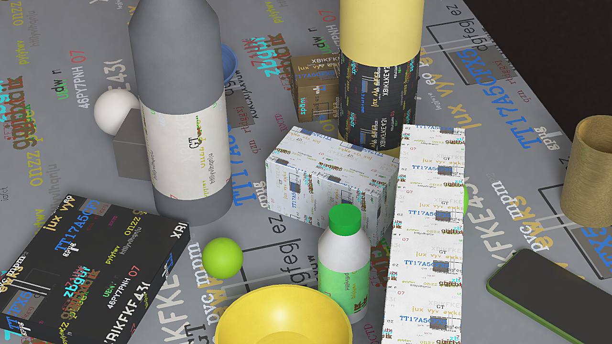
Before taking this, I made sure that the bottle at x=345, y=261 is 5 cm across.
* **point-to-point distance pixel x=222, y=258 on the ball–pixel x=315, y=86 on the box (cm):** 29
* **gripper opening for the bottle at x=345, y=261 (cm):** 5
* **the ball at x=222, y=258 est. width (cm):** 4
